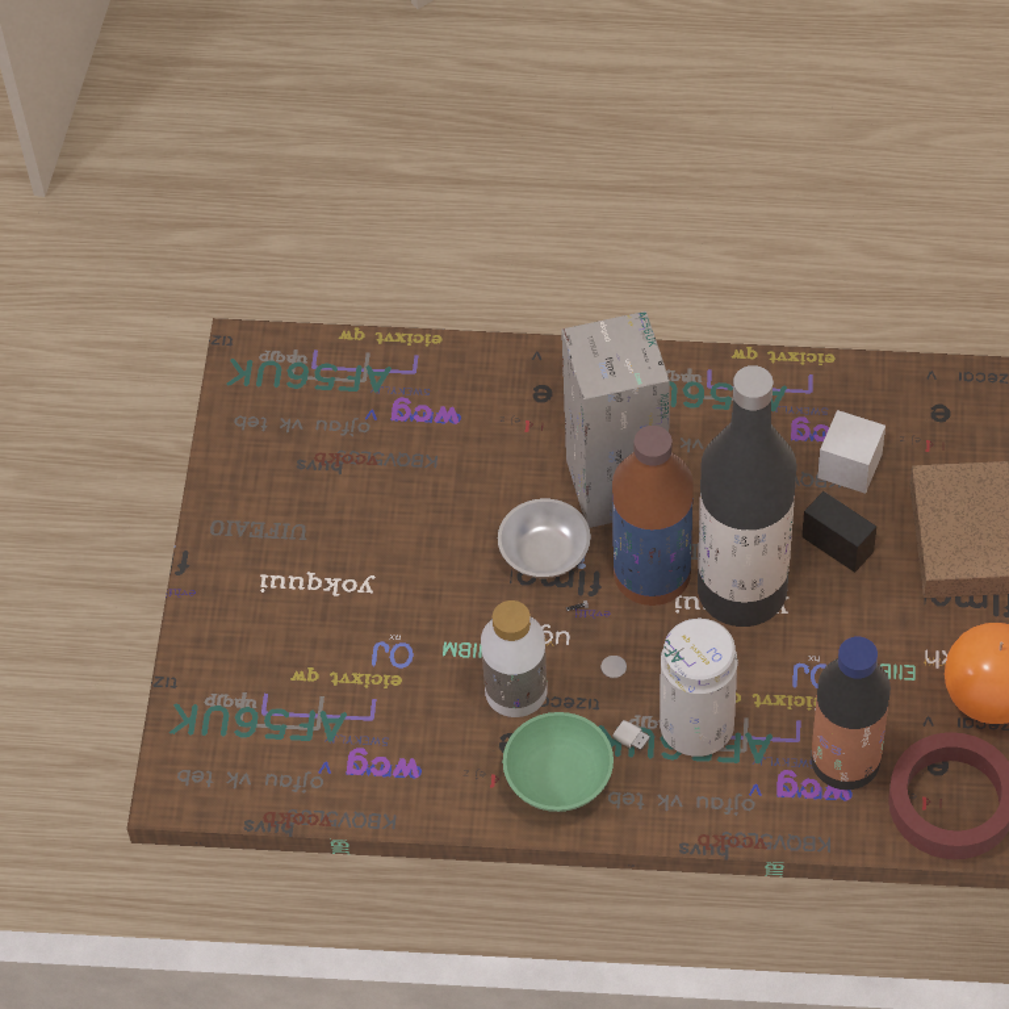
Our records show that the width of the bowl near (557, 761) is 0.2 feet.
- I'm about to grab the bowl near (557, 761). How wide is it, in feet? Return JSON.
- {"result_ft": 0.2}
